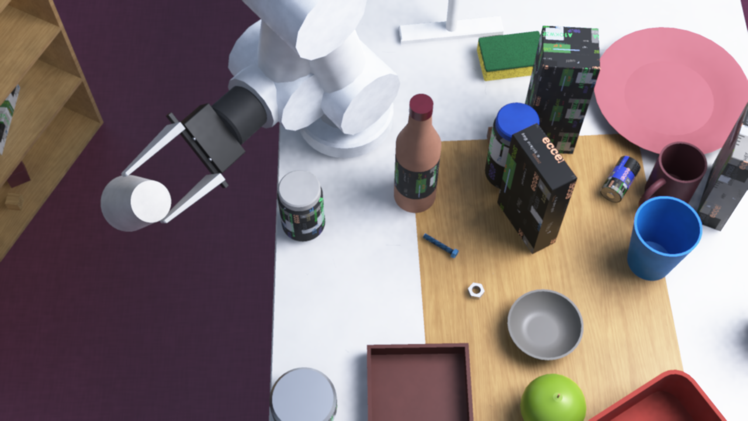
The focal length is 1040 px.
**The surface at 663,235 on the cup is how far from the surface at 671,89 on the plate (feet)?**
My estimate is 0.9 ft.

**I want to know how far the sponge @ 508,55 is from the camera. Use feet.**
Approximately 5.1 ft.

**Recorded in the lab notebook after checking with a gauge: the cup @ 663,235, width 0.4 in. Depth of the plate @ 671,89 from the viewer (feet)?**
Estimated at 5.2 ft.

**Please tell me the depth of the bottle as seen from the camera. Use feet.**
4.4 ft from the camera.

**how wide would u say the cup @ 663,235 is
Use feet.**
I think there's been a mix-up: it looks like 0.4 ft, not 0.4 in.

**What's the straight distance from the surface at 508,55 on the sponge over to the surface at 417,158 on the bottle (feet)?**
It's about 1 ft.

